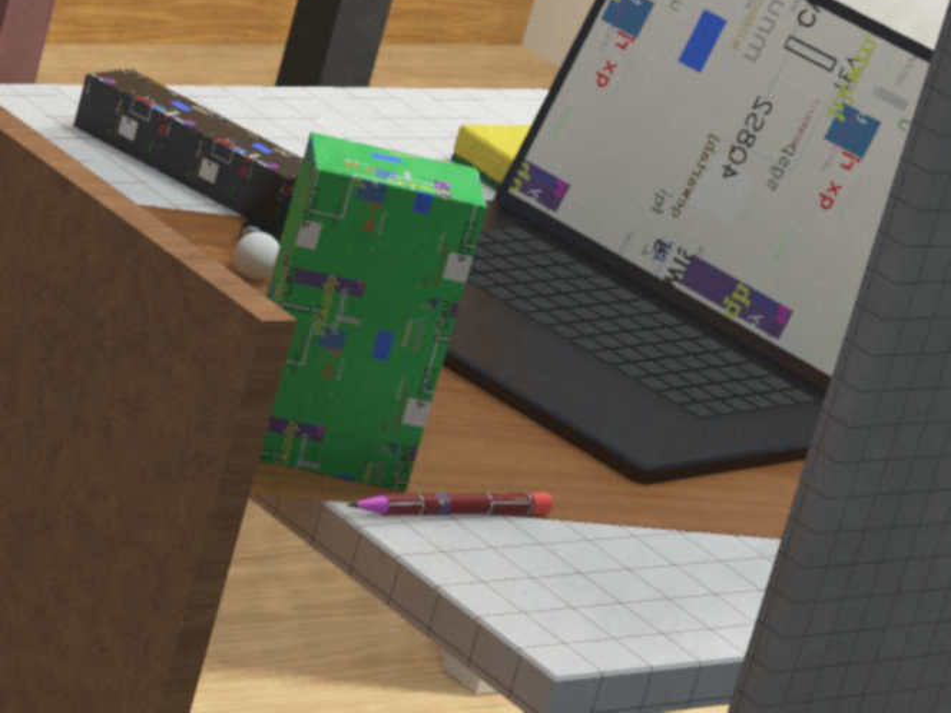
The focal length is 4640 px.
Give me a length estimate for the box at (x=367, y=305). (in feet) 0.6
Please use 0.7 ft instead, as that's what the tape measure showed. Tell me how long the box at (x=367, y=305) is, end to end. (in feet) 0.7
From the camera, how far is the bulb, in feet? 10.7
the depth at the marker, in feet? 9.8
